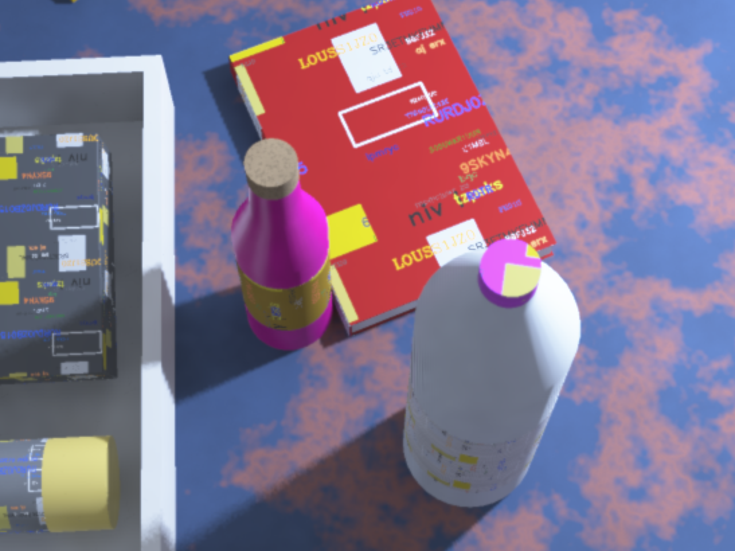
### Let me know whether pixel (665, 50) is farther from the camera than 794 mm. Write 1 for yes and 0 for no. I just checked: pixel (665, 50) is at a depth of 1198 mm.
1

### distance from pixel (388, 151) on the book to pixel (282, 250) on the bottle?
220 mm

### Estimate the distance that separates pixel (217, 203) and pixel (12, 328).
200 mm

